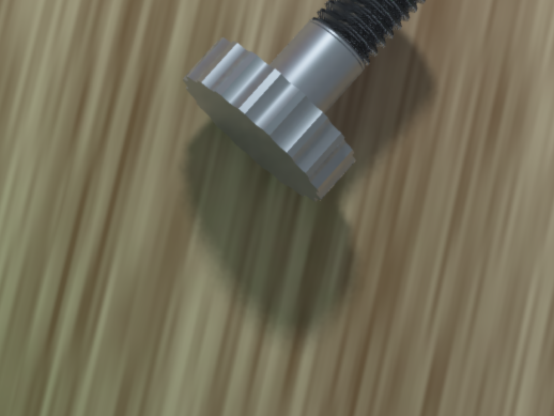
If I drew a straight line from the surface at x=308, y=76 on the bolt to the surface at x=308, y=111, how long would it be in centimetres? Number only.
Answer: 1.6
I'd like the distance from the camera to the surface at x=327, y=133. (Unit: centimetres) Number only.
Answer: 71
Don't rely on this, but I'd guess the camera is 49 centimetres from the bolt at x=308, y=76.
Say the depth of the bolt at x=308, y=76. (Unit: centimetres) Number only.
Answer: 71.9
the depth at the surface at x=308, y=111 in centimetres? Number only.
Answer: 70.6
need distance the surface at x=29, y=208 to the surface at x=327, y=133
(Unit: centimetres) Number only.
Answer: 8.8
